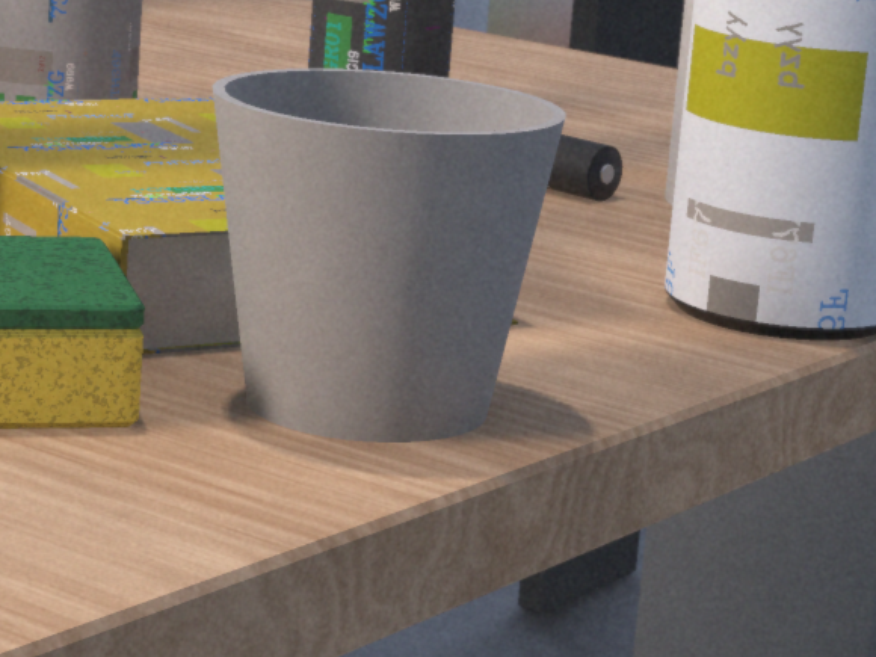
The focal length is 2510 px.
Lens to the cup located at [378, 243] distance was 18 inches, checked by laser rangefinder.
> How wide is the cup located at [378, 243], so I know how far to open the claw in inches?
2.2 inches wide.
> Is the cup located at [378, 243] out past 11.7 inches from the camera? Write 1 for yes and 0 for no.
1
